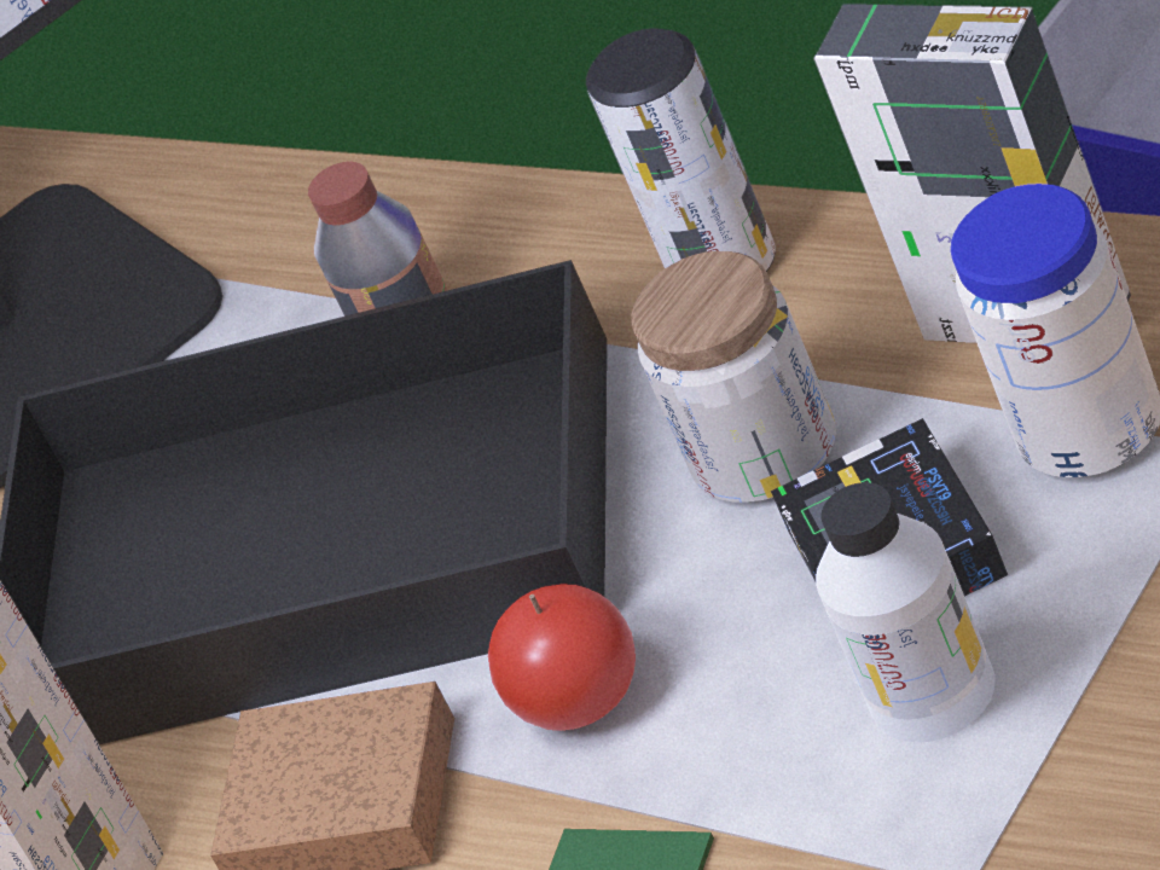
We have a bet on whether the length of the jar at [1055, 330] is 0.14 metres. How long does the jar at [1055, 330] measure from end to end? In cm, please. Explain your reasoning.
Distance ~ 203.3 cm
Endpoints: (1005, 190), (1104, 471)
Size in pixels = sqrt((1104 - 1005)**2 + (471 - 190)**2) = 298 px
Focal length ~ 4670 px
Real size = distance * size in pixels / focal length = 203.3 * 298 / 4670 = 13.0 cm
